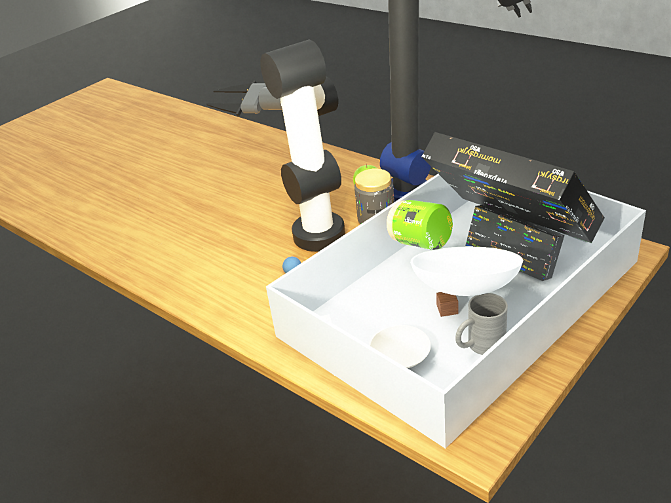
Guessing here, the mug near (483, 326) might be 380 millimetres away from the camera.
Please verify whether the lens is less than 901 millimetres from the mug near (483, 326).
no
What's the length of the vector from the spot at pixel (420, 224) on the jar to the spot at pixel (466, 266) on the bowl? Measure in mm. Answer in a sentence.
The segment joining the spot at pixel (420, 224) on the jar and the spot at pixel (466, 266) on the bowl has a length of 121 millimetres.
